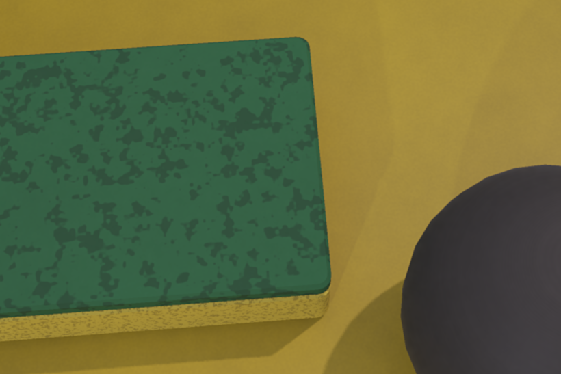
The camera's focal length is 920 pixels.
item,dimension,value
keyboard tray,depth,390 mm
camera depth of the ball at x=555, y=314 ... 176 mm
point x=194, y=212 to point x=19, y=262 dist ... 44 mm
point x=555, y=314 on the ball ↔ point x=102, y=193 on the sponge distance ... 114 mm
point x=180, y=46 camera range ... 247 mm
